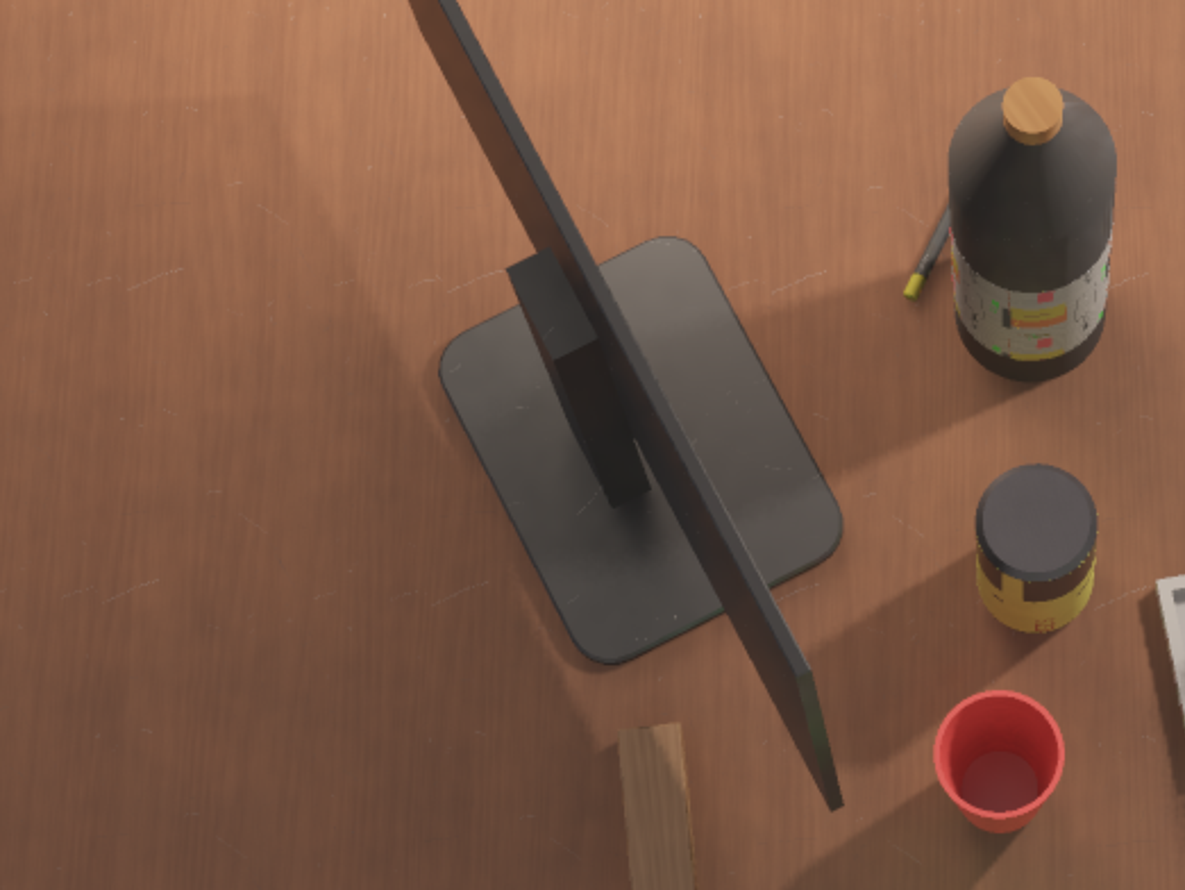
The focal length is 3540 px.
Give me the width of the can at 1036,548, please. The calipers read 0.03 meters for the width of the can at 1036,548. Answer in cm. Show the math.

Actual size = 3.0 cm (from the question)
No estimate is needed, so the answer is 3.0 cm.
